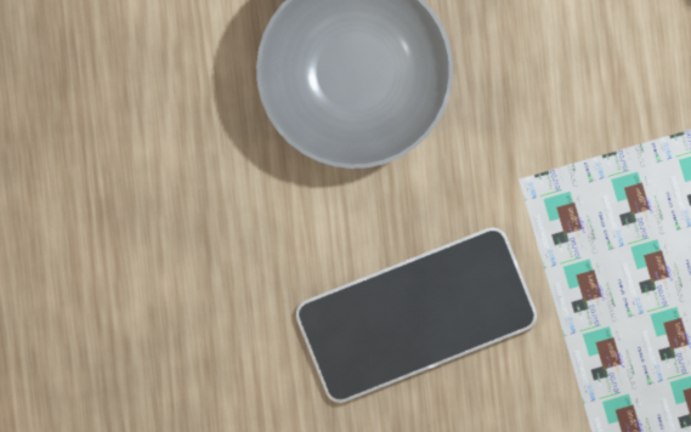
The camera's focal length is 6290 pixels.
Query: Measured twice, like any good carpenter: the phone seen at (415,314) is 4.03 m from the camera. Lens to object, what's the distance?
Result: 4.03 m
